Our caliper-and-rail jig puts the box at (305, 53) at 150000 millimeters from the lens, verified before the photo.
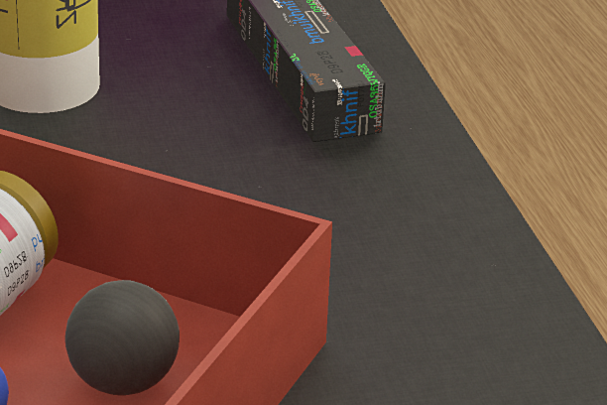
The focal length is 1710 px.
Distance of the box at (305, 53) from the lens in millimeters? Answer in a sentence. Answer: I think there's been a mix-up: it looks like 1106 millimeters, not 150000 millimeters.
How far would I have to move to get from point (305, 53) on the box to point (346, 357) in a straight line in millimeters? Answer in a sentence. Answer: They're about 277 millimeters apart.
